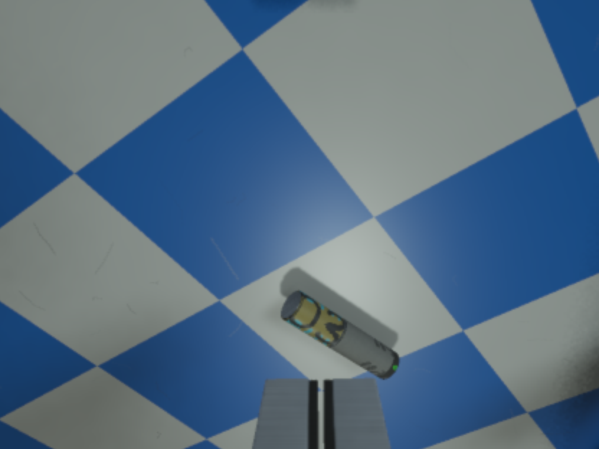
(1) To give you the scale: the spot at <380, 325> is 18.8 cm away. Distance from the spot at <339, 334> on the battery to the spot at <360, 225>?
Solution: ~3.8 cm
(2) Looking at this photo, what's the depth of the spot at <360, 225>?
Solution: ~16.3 cm
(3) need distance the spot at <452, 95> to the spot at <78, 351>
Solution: ~15 cm
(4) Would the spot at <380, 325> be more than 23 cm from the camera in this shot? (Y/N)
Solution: N
